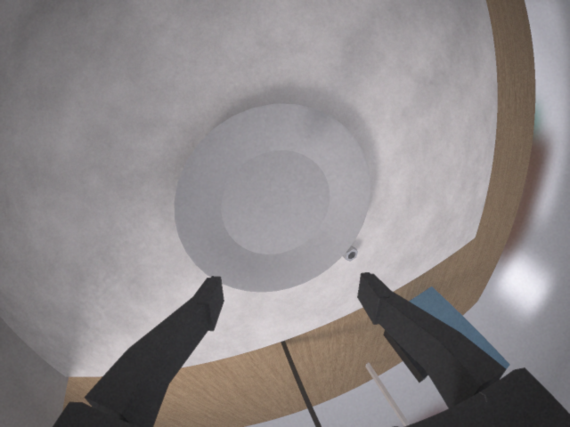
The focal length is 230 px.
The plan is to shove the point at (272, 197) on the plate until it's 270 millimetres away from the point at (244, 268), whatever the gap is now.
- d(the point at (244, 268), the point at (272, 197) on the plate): 90 millimetres.
